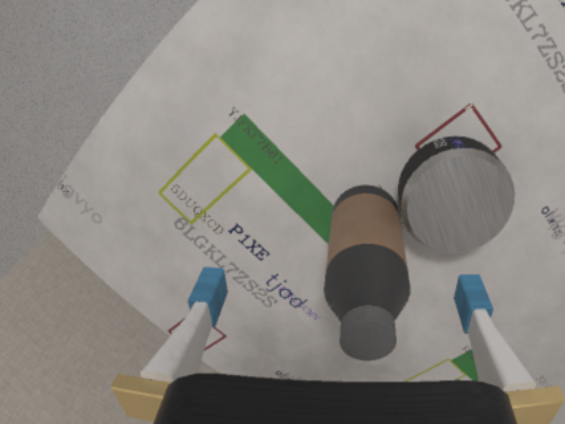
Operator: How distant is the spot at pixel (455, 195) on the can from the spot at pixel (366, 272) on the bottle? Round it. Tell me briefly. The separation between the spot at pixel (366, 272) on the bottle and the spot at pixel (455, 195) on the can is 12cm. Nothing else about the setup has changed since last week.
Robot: 12cm, going by the figure you gave.
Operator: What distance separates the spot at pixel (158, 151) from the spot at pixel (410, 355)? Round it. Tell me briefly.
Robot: Straight line: 39cm.
